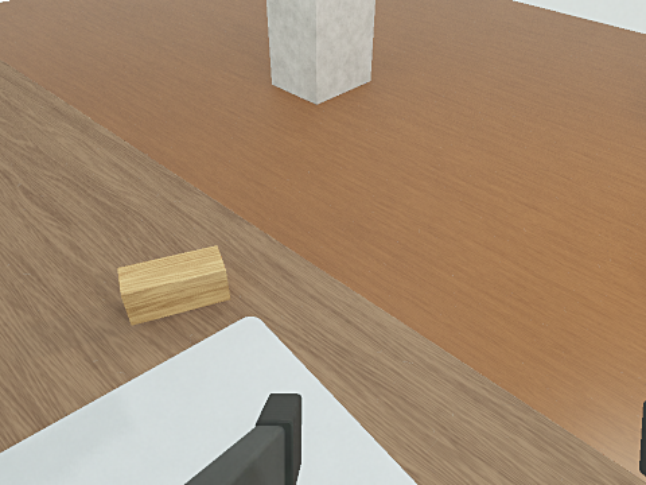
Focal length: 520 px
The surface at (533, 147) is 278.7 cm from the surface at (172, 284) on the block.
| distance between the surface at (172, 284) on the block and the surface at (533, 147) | 278.7 cm |
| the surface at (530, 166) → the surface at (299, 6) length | 161.3 cm |
